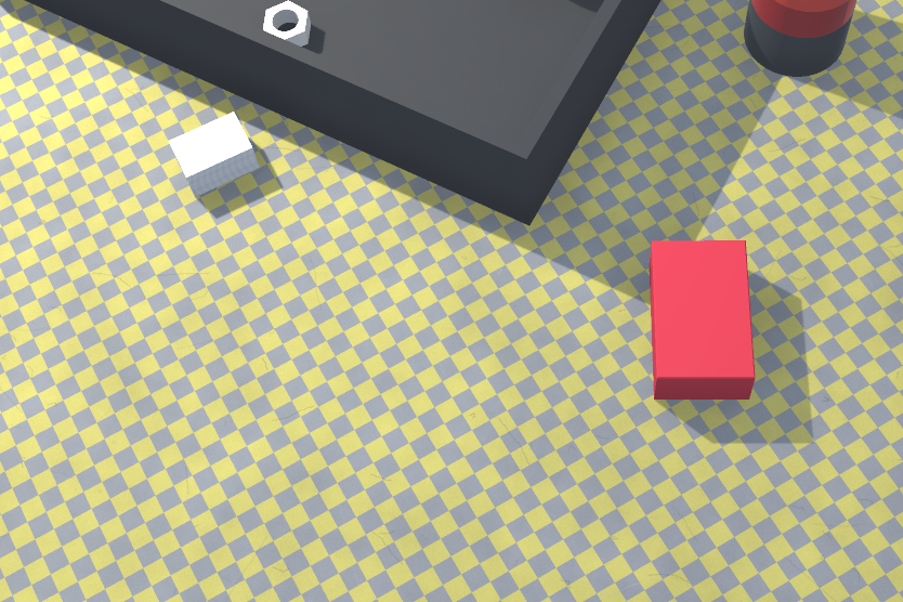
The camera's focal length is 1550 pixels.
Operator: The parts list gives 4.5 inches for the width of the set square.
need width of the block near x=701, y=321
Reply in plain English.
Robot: Probably around 2 inches.
